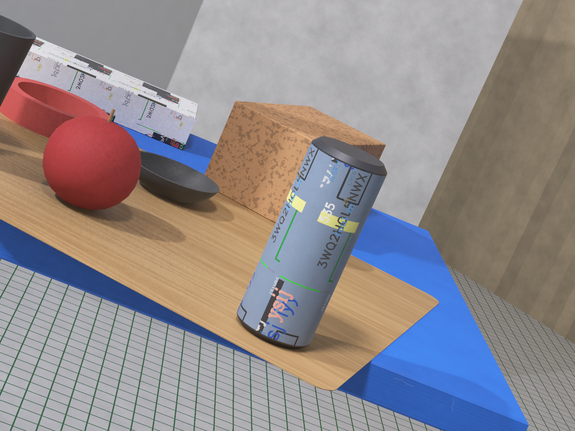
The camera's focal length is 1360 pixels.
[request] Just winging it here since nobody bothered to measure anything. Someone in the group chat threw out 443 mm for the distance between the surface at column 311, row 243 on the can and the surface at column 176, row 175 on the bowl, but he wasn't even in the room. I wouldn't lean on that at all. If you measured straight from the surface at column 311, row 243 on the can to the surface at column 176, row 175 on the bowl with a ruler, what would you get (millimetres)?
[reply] Roughly 328 mm
